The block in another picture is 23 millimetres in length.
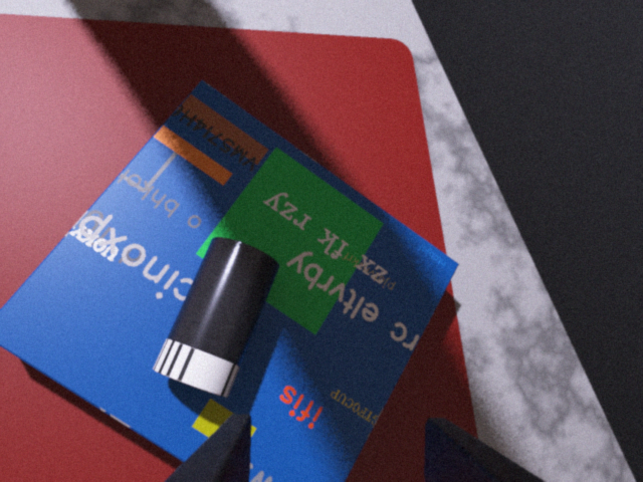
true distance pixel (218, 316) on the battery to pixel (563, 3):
612 millimetres.
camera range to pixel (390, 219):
267 millimetres.
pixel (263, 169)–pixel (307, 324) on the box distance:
82 millimetres.
